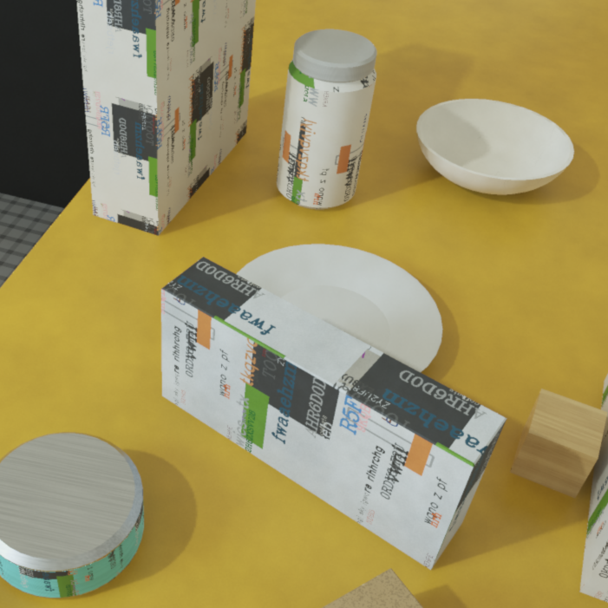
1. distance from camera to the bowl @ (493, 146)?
About 74.9 cm.
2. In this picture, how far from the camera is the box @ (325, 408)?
About 42.5 cm.
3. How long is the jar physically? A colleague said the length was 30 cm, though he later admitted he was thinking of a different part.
About 13.7 cm.
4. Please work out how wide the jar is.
About 6.3 cm.
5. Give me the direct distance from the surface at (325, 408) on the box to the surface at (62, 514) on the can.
About 14.4 cm.
